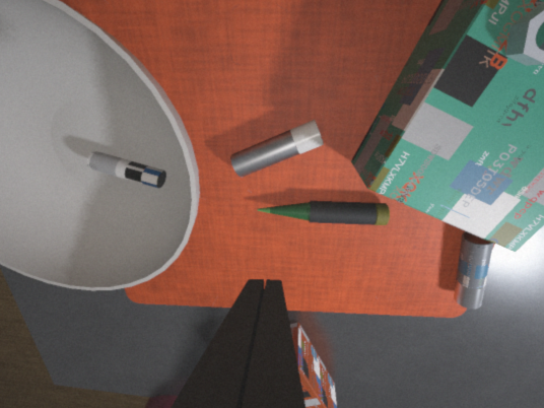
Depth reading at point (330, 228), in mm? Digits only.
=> 212
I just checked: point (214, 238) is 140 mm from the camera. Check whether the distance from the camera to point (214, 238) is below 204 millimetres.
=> Yes.
